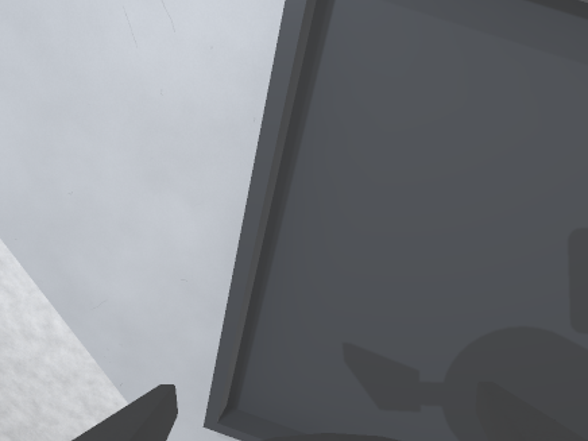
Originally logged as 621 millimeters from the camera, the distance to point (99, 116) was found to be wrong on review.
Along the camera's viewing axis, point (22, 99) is 230 millimeters out.
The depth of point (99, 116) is 222 millimeters.
